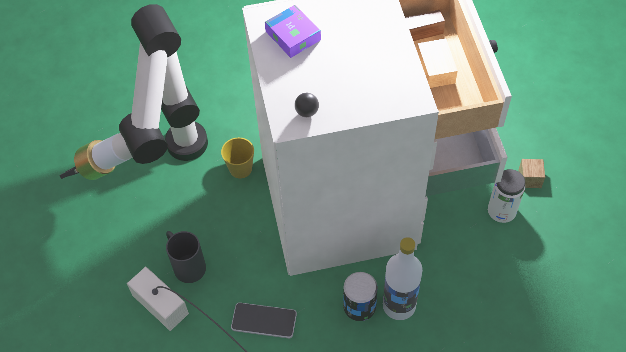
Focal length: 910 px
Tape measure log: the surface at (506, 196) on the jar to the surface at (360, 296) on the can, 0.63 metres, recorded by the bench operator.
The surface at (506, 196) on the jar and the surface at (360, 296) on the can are 0.63 metres apart.
